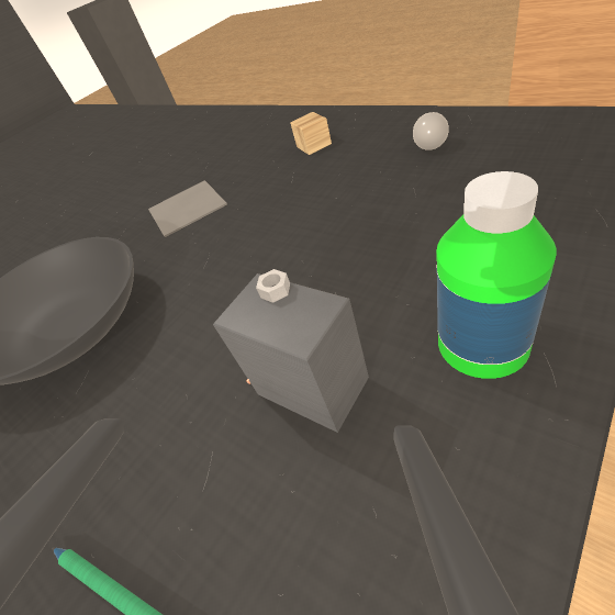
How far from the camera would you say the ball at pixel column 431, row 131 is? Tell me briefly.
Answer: Around 41.1 cm.
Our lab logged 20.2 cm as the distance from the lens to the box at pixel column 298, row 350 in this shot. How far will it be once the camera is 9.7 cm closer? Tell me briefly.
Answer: It works out to 10.5 cm.
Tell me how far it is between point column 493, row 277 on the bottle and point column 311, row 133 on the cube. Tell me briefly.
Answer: It comes to 38.5 cm.
